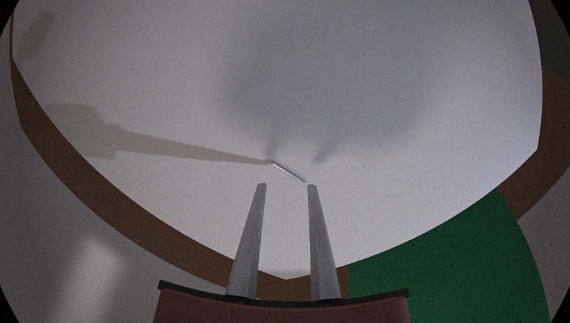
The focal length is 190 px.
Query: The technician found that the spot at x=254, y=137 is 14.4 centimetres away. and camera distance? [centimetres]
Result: 14.4 centimetres
